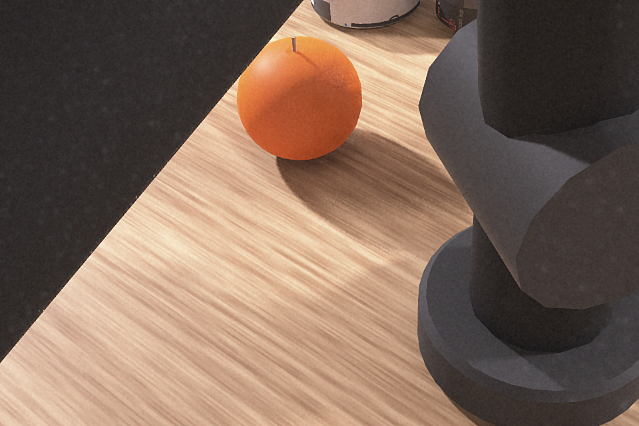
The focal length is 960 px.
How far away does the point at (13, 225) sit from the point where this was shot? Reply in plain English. 8 in, roughly.
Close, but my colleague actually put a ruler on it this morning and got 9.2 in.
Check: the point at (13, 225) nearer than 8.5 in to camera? No.
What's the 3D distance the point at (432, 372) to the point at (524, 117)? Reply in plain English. I get 7.7 in.
